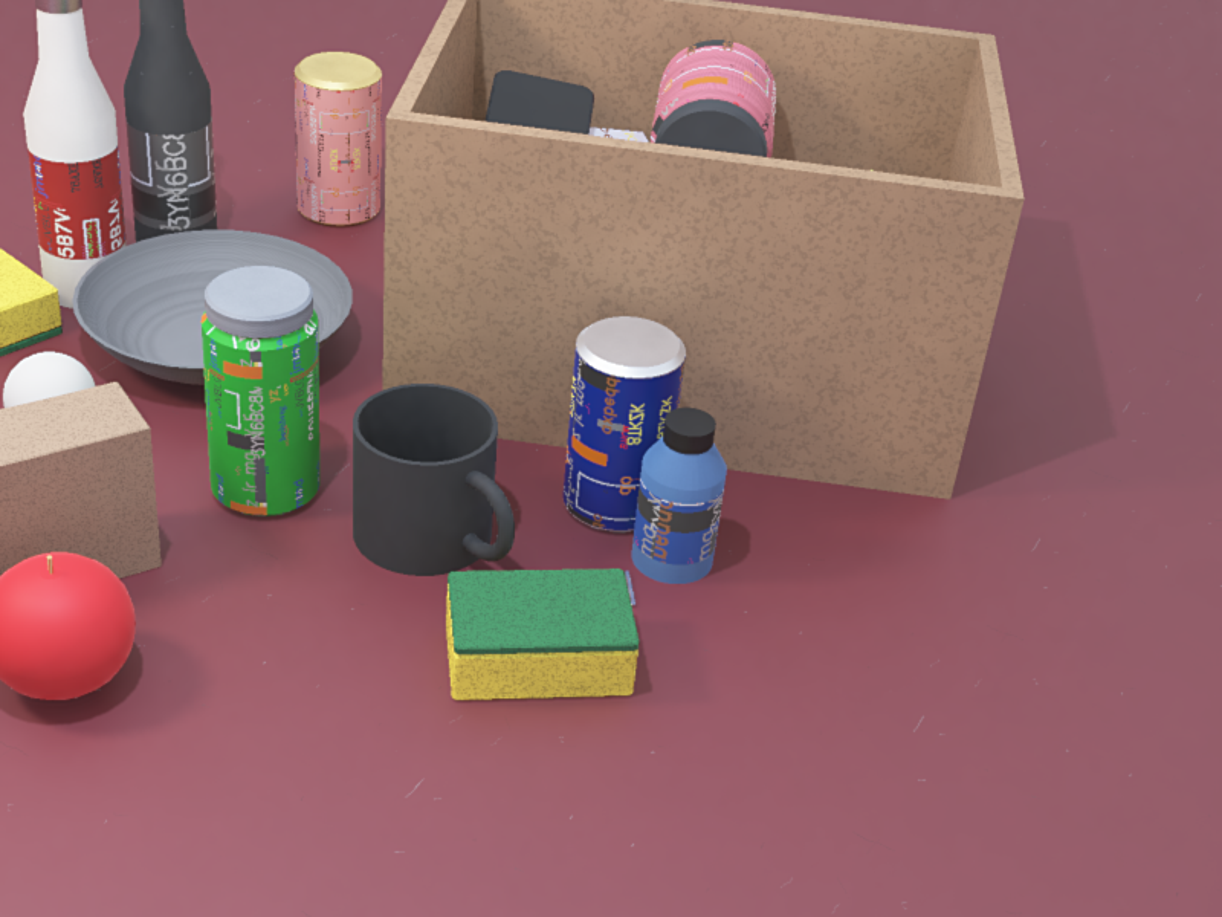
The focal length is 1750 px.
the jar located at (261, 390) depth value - 40 inches
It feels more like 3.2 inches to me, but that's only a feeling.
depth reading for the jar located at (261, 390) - 40 inches
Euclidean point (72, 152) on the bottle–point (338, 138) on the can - 8.7 inches
